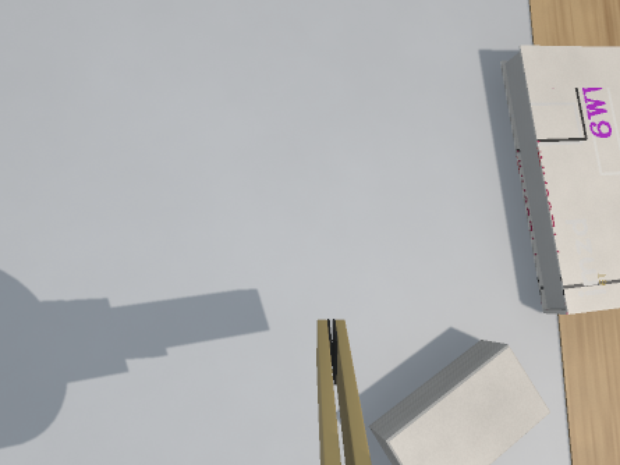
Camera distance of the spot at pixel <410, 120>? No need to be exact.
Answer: The distance between the lens and the spot at pixel <410, 120> is 0.23 m.
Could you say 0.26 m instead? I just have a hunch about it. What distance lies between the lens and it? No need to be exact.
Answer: The spot at pixel <410, 120> is at a depth of 0.23 m.
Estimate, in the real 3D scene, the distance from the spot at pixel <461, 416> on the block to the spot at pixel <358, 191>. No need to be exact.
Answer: The distance from the spot at pixel <461, 416> on the block to the spot at pixel <358, 191> is 0.11 m.
